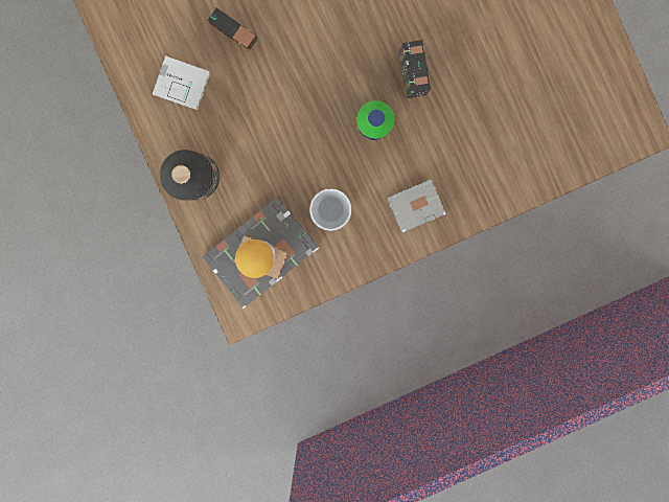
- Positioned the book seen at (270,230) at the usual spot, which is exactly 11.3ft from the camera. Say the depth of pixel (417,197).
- Pixel (417,197) has a depth from the camera of 11.3ft.
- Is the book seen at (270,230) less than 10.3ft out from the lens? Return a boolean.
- false
